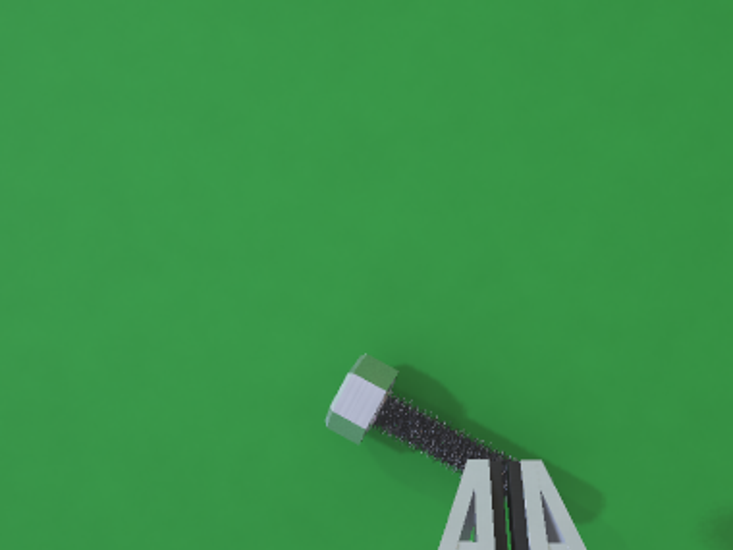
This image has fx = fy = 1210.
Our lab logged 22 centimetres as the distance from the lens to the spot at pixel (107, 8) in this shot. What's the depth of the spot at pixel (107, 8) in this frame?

22 centimetres

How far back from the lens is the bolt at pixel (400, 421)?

20.2 centimetres

